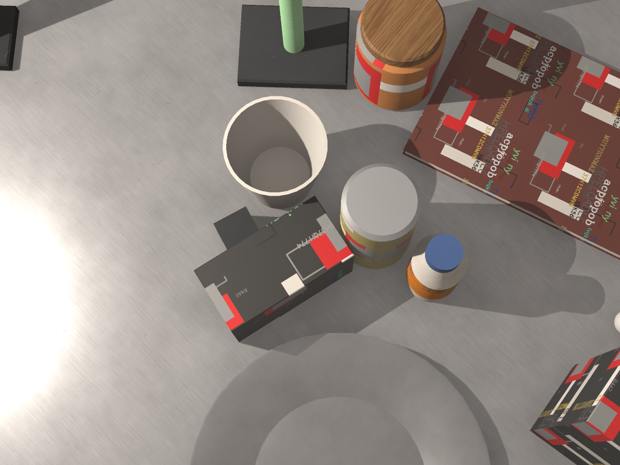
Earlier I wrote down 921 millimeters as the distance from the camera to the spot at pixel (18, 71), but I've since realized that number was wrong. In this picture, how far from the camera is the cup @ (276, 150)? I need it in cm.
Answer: Approx. 91.1 centimeters
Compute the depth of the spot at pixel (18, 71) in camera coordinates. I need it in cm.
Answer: Approx. 93.9 centimeters
